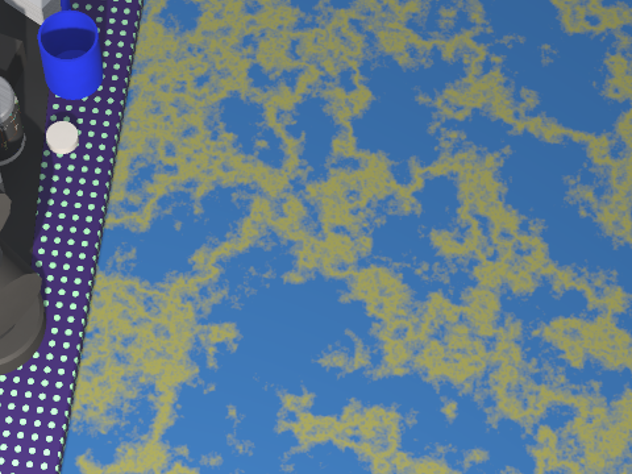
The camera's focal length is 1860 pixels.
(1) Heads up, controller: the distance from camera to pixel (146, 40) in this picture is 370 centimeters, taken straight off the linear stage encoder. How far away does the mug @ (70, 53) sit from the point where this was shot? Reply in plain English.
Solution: 267 centimeters.
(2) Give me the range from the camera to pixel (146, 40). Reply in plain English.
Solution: 370 centimeters from the camera.
